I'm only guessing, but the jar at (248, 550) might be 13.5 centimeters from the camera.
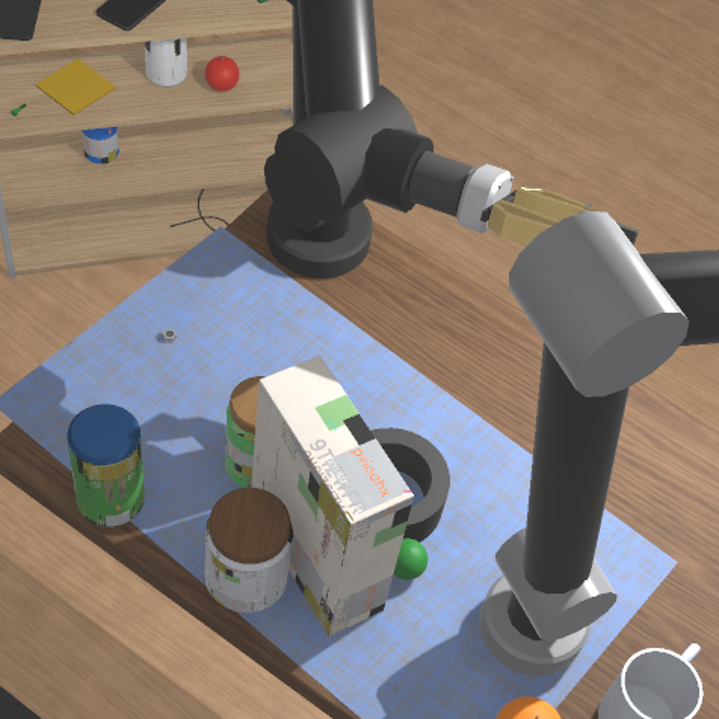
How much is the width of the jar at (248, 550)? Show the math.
Distance from the camera ≈ 119.8 cm
Endpoints: (206, 550), (290, 550)
Apparent size = 290 - 206 = 84 px
Focal length ≈ 1350 px
Physical size = distance from the camera × apparent size / focal length = 119.8 × 84 / 1350 = 7.5 cm
